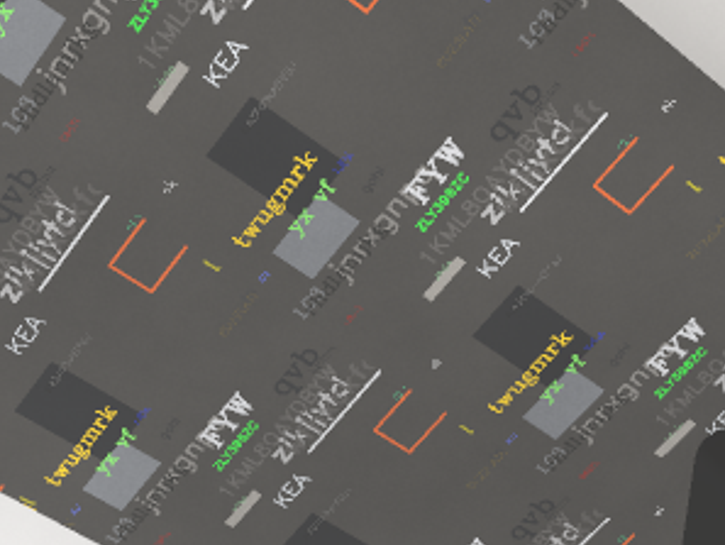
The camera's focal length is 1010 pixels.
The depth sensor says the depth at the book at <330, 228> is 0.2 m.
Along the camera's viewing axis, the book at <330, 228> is 0.2 m out.
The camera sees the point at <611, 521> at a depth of 0.24 m.
